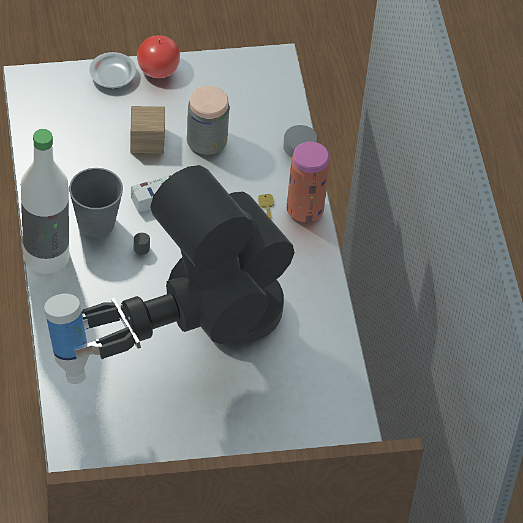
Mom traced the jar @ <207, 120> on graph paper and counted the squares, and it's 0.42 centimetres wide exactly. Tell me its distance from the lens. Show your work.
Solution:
0.42 centimetres can't be right, so I'll go by the picture.
Physical size ≈ 6.8 cm
Endpoints: (187, 118), (228, 121)
Apparent size = √((228 − 187)² + (121 − 118)²) = 41 px
Focal length ≈ 2210 px
Distance = focal length × physical size / apparent size = 2210 × 6.8 / 41 = 366.5 cm
